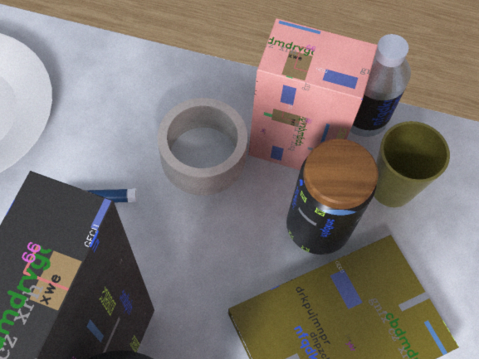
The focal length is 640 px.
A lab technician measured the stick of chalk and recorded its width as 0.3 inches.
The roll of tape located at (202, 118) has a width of 3.6 inches.
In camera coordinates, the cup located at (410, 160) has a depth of 27 inches.
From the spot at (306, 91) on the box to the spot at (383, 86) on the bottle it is 4.5 inches.
